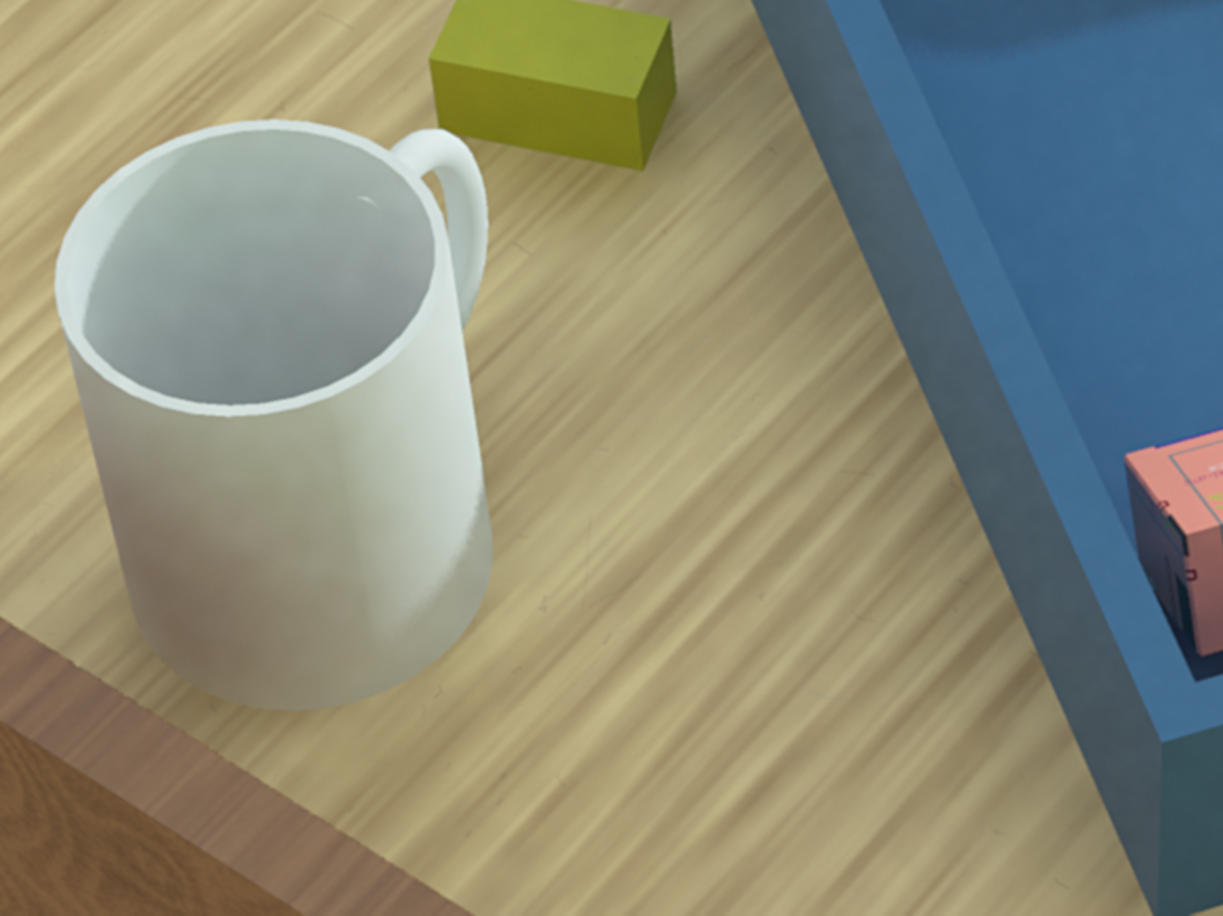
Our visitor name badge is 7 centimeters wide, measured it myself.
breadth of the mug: 9.1 centimeters.
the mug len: 14.5 centimeters.
